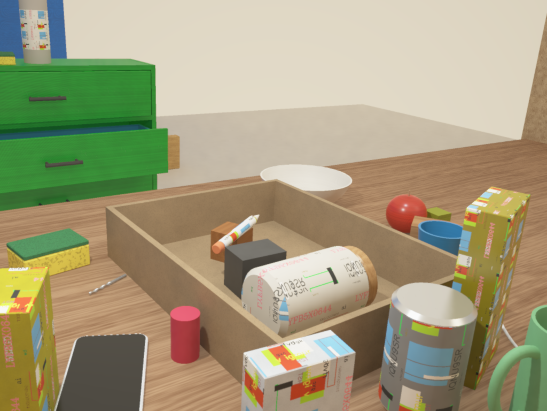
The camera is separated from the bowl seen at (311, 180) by 1.118 meters.
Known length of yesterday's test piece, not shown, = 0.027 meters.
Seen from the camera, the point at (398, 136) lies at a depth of 5.095 meters.
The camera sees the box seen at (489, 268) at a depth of 0.508 meters.
